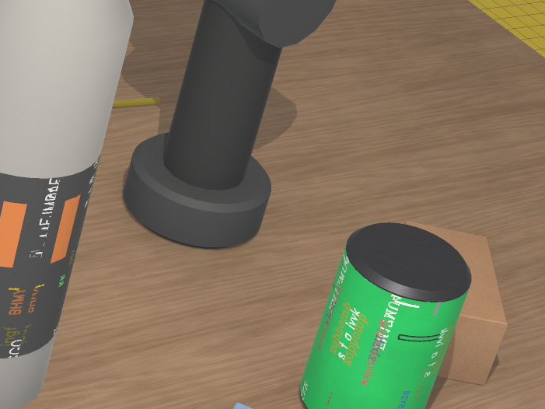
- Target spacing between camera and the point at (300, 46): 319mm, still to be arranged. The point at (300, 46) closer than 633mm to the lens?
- Nope.
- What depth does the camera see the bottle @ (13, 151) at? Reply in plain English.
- The depth is 992mm.
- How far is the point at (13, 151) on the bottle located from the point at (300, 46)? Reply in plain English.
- Roughly 594mm.
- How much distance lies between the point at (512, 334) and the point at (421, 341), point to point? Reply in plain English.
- Around 191mm, point to point.
